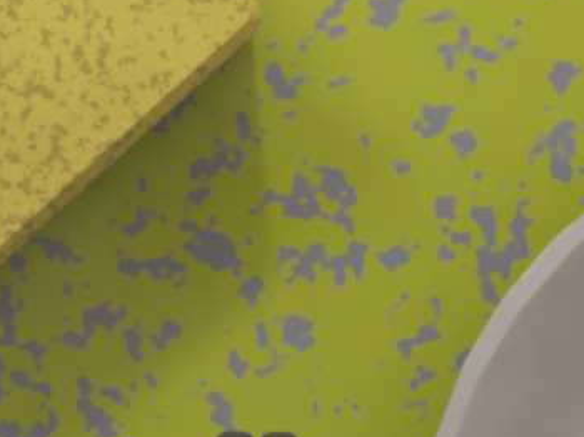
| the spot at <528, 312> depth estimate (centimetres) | 13.1 |
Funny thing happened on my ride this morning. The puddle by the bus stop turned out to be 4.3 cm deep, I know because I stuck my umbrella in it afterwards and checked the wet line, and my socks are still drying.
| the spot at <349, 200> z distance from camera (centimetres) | 14.2 |
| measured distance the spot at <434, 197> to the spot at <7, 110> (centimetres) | 9.2 |
